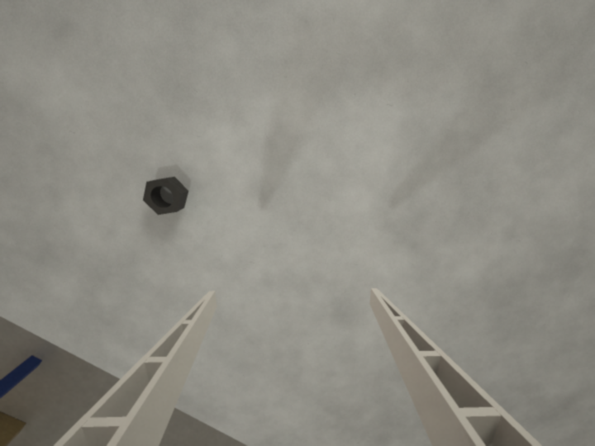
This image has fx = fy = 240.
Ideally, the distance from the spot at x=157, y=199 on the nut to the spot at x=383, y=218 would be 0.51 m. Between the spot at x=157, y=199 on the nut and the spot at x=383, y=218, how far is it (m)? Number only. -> 0.18
